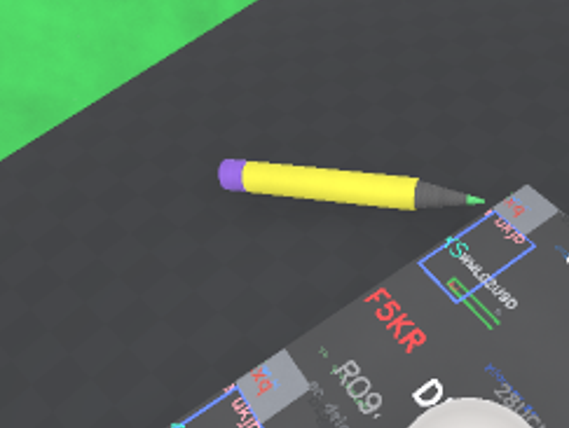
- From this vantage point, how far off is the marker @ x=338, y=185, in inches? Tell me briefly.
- 10.3 in from the camera.
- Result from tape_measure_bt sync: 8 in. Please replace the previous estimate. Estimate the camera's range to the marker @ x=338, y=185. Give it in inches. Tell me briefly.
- 8 in from the camera.
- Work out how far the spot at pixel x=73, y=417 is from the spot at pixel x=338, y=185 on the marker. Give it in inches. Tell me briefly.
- It comes to 5.1 in.
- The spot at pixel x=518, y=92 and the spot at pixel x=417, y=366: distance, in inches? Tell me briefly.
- 6.3 in
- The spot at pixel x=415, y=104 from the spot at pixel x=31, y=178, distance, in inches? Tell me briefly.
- It comes to 7.5 in.
